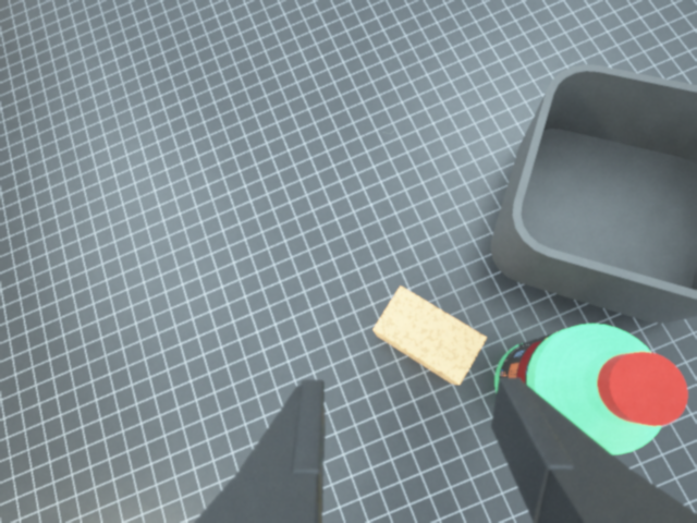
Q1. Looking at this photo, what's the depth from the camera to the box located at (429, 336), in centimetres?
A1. 30.6

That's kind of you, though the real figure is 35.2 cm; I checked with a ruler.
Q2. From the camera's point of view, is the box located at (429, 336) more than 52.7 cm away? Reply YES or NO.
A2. NO.

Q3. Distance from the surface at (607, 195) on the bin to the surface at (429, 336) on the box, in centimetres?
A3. 22.3

